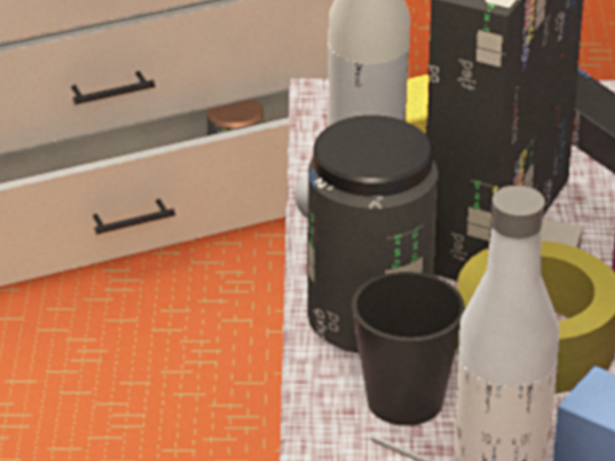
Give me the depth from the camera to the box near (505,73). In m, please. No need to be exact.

About 1.6 metres.

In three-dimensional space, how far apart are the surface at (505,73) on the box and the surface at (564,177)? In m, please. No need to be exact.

About 0.2 metres.

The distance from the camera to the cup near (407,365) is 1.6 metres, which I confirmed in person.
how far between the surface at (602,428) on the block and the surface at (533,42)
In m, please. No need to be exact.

About 0.3 metres.

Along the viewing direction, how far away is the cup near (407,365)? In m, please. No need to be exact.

1.6 metres.

